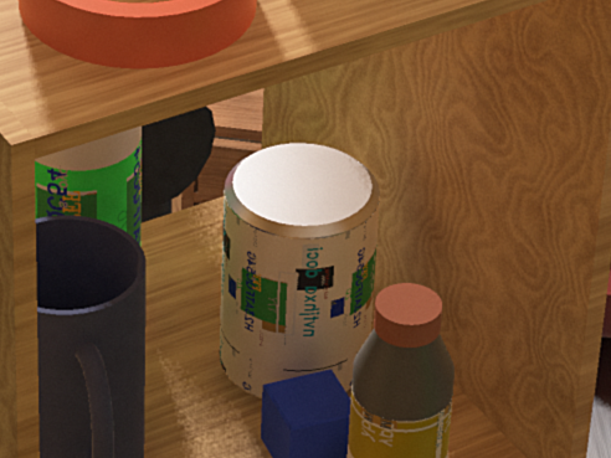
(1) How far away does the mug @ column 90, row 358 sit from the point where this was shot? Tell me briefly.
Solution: Looks like 139 cm.
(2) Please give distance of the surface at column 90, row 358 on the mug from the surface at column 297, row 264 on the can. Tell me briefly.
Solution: Estimated: 13 cm.
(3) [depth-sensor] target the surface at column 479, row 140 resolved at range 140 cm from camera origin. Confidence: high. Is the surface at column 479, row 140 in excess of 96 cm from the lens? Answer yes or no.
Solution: yes
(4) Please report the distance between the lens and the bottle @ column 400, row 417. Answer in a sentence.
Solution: That's 136 cm.
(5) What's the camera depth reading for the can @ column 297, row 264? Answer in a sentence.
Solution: It's 142 cm away.
